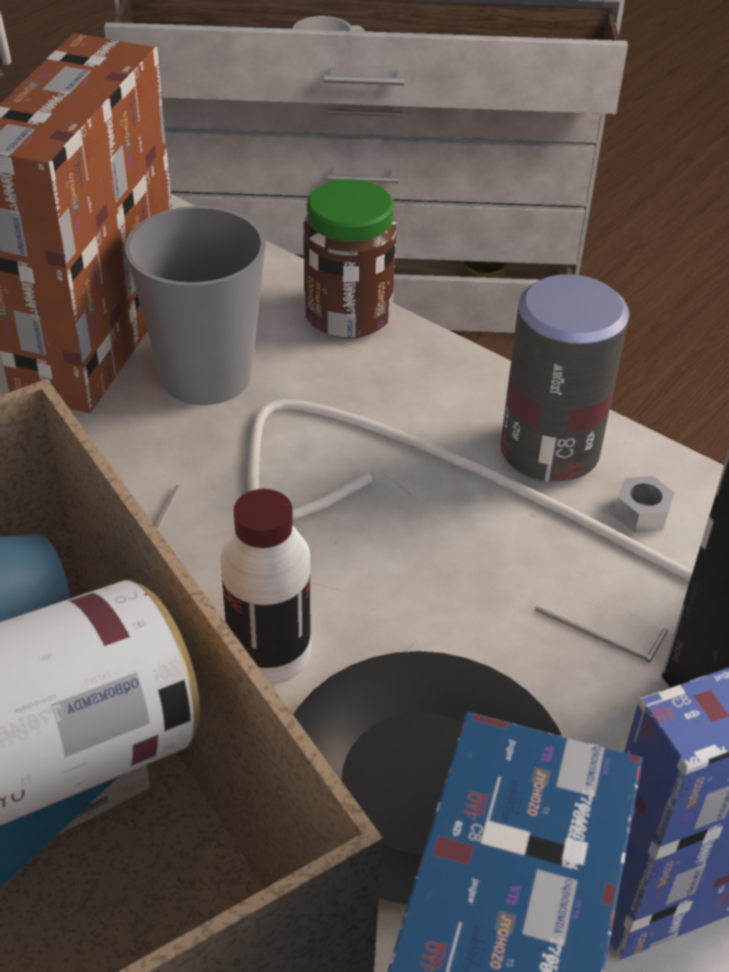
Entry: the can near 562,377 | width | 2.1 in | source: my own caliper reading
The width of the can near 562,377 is 2.1 in.
